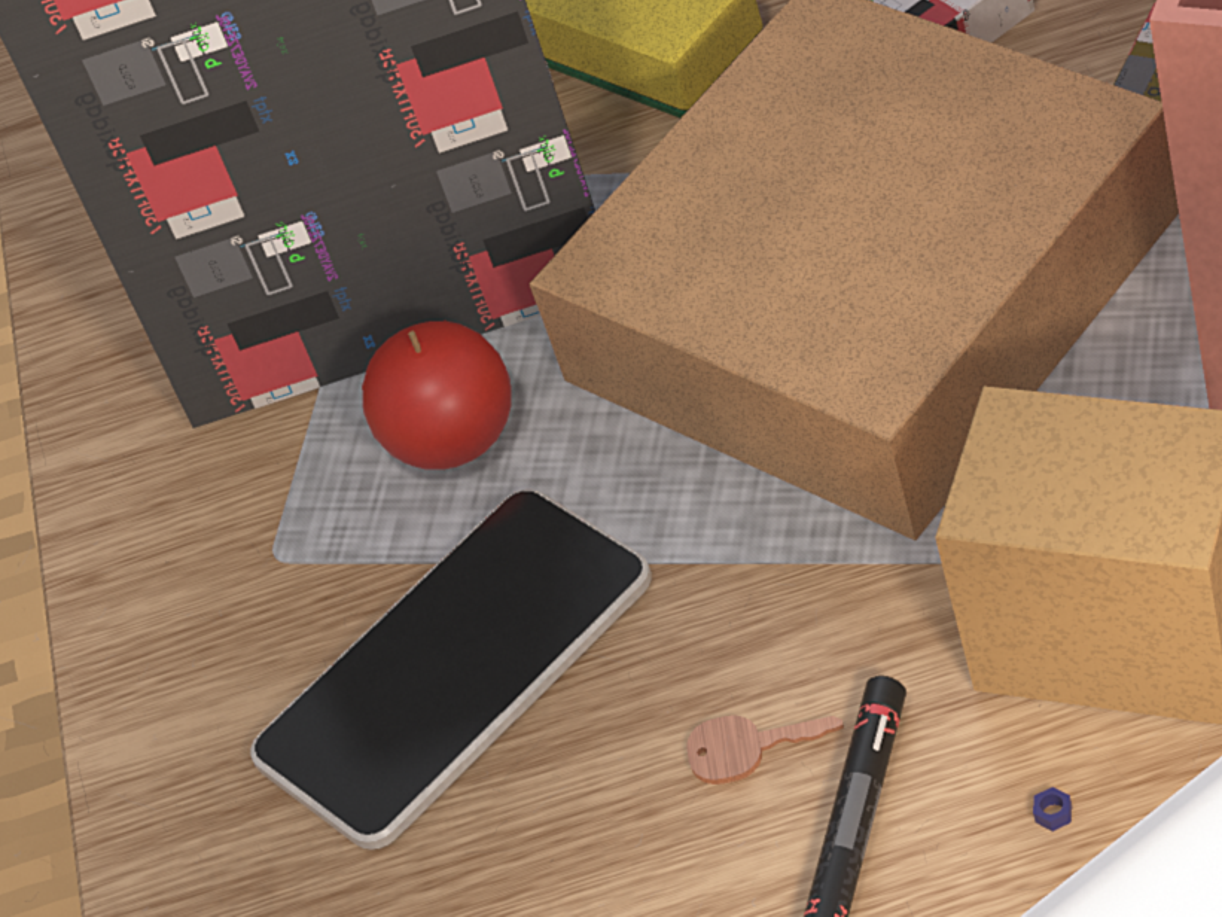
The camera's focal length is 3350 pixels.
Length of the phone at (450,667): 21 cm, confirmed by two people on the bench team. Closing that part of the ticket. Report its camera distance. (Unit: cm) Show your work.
Physical span ≈ 21.0 cm (from the question)
Edge pixels: (307, 805), (592, 524)
Span in pixels = √((592 - 307)² + (805 - 524)²) = 400 px
Depth = focal length · physical span / span in pixels = 3350 · 21.0 / 400 = 175.9 cm
